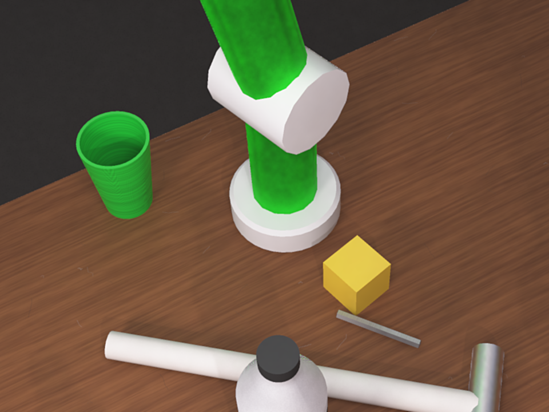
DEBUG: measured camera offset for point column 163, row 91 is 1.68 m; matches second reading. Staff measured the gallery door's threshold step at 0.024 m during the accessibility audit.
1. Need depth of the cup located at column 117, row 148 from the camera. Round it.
about 0.79 m
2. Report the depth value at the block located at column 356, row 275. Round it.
about 0.73 m
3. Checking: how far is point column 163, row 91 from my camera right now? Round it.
1.68 m
